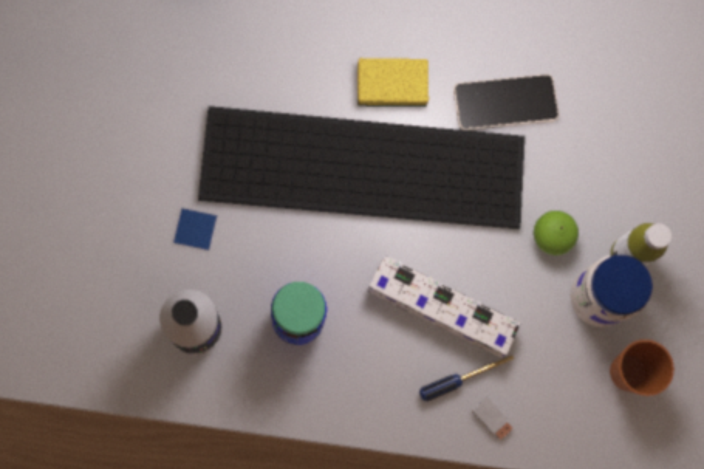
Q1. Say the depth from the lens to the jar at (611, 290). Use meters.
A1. ~1.4 m

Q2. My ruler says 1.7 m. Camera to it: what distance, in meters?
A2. 1.7 m

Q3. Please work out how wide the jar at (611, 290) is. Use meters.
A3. ~0.1 m

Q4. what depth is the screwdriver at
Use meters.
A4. ~1.8 m

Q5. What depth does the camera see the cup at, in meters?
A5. ~1.8 m

